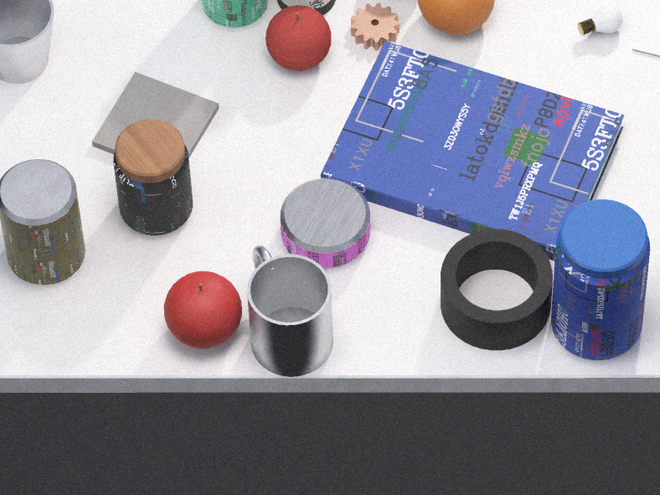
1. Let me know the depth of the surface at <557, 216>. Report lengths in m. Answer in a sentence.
The distance between the lens and the surface at <557, 216> is 3.28 m.
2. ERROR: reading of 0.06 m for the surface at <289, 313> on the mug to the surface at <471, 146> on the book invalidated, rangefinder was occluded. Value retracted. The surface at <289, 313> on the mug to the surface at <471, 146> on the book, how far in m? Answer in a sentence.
From the surface at <289, 313> on the mug to the surface at <471, 146> on the book it is 0.25 m.
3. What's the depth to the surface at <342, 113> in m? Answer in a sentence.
The distance from the camera to the surface at <342, 113> is 3.37 m.
